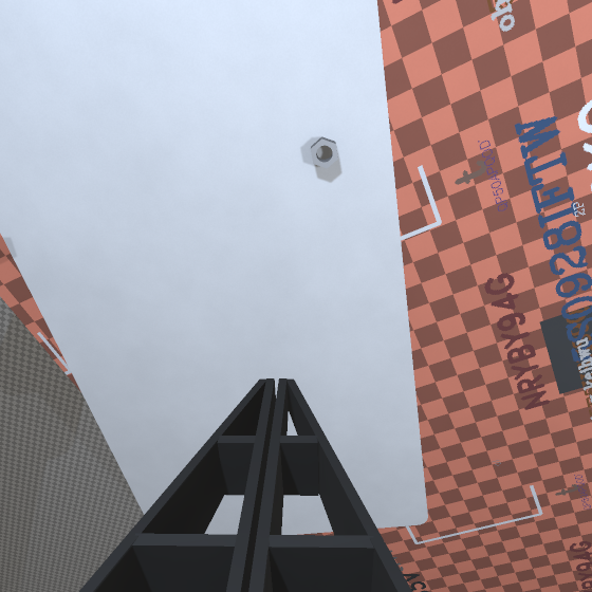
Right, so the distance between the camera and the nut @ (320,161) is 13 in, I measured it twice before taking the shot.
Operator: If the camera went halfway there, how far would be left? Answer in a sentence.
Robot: It works out to 6.5 in.
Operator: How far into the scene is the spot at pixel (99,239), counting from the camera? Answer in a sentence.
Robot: The camera is separated from the spot at pixel (99,239) by 14.8 in.
